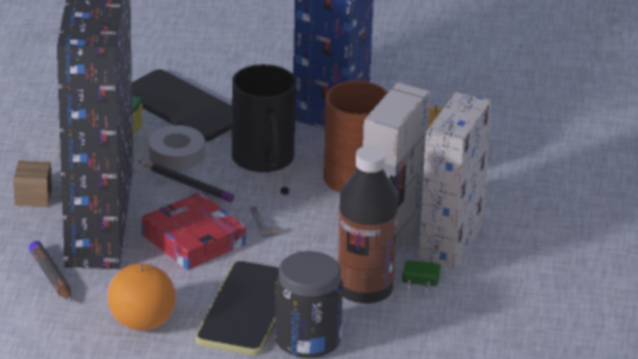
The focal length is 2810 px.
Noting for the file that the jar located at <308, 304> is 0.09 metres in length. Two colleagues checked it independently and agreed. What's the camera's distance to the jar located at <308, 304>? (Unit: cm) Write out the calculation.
True span = 9.0 cm (from the question)
Endpoints: (306, 358), (310, 252)
Span in pixels = √((310 − 306)² + (358 − 252)²) = 106 px
Depth = focal length × true span / span in pixels = 2810 × 9.0 / 106 = 238.6 cm
